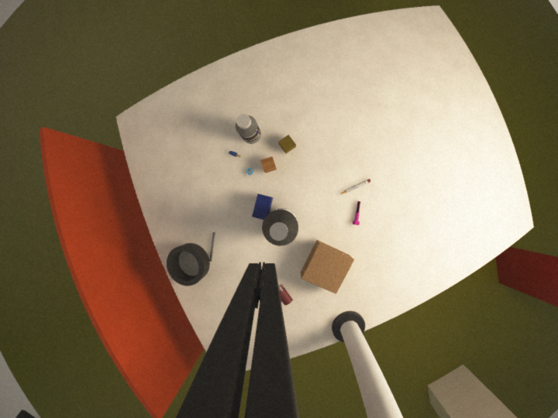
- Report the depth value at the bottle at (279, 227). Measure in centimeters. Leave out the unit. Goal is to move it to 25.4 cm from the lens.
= 42.3
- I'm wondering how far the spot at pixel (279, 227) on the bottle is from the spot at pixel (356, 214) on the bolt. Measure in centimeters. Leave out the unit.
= 26.9
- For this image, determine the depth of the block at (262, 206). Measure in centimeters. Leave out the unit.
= 58.4
